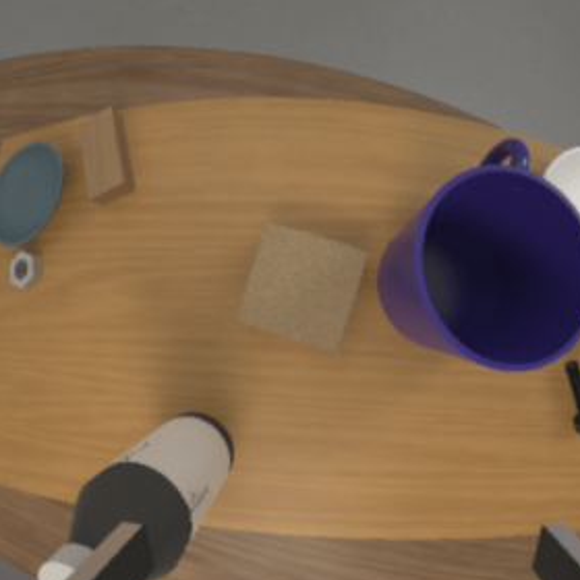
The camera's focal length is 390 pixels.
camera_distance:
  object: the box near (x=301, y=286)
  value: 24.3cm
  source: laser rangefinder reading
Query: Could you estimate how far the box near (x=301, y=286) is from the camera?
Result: 24.3cm
